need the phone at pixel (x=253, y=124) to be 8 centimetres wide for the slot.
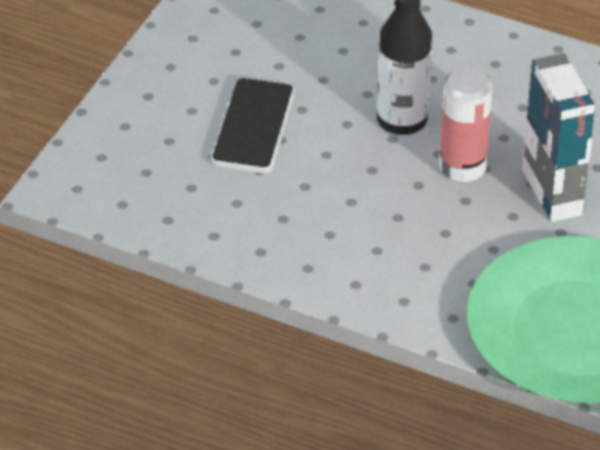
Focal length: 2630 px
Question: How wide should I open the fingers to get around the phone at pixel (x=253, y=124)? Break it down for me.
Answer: Distance ~ 302.6 cm
Edges: (224, 116), (281, 133)
Apparent size = sqrt((281 - 224)**2 + (133 - 116)**2) = 59 px
Real size = distance * apparent size / focal length = 302.6 * 59 / 2630 = 6.8 cm
